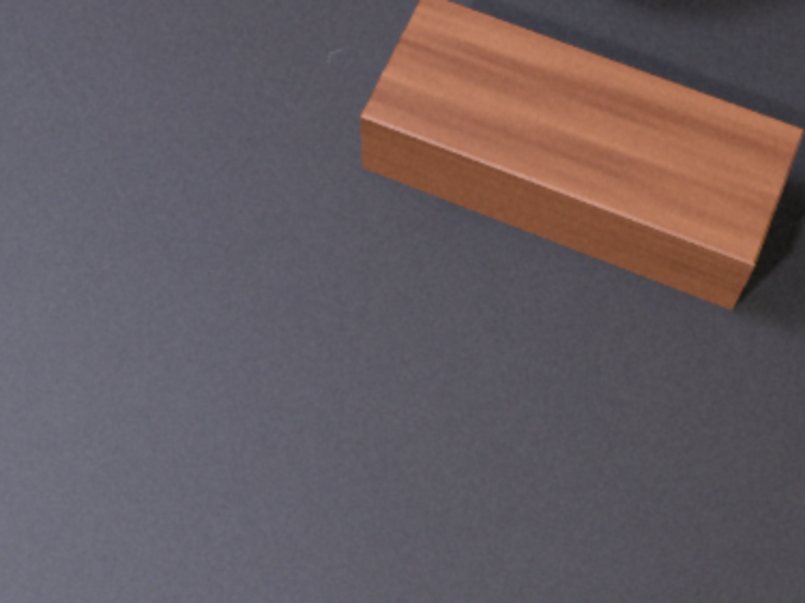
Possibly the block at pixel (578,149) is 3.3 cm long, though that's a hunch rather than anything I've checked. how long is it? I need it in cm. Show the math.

Distance ≈ 39.0 cm
Edge pixels: (383, 75), (771, 220)
Size in the image = sqrt((771 - 383)^2 + (220 - 75)^2) = 414 px
Focal length ≈ 1510 px
True size = distance * size in the image / focal length = 39.0 * 414 / 1510 = 10.7 cm
